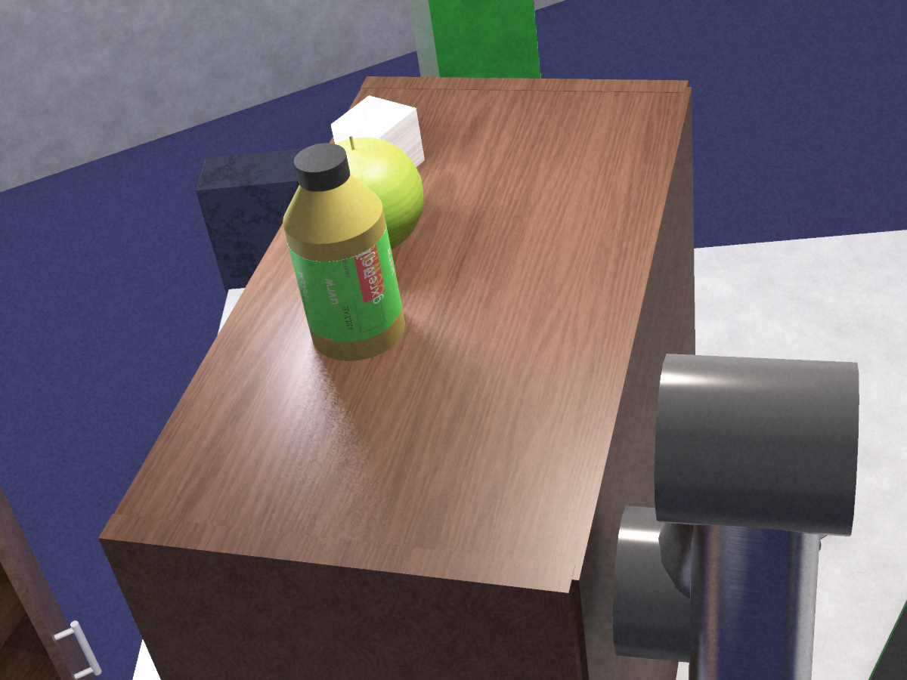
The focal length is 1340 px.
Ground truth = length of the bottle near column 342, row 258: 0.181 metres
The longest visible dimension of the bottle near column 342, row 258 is 0.181 metres.
